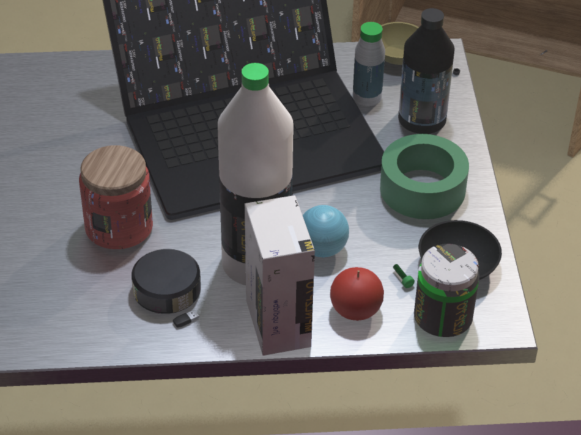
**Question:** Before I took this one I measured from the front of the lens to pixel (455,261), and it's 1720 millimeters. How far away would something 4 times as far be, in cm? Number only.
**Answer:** 688

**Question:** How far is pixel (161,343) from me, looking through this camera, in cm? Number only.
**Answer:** 175

